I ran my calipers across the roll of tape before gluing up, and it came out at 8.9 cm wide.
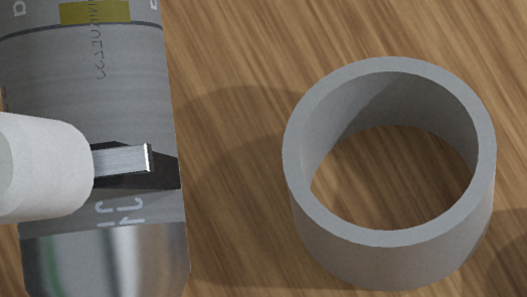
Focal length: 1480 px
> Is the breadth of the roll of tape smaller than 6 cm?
no
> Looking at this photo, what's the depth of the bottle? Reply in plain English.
The range from the camera to the bottle is 56.8 cm.
